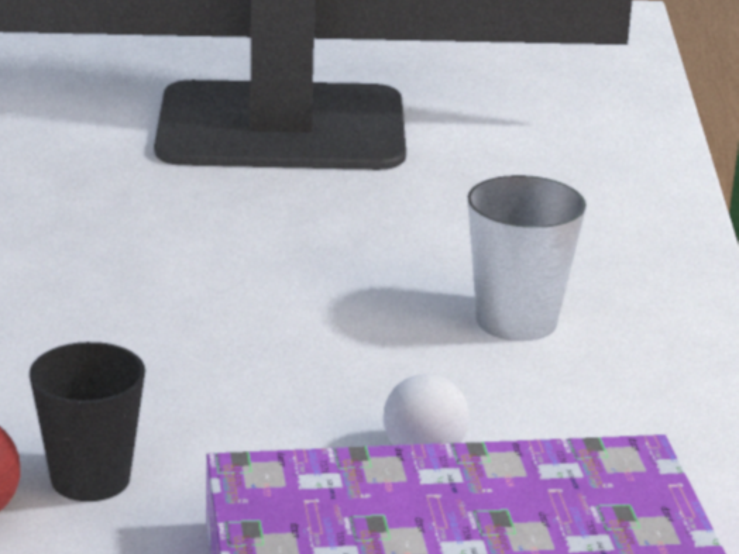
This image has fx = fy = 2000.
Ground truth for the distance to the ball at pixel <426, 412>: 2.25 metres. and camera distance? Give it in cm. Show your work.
Depth = 225.0 cm (from the question)
There's nothing to calculate: the depth is 225.0 cm.
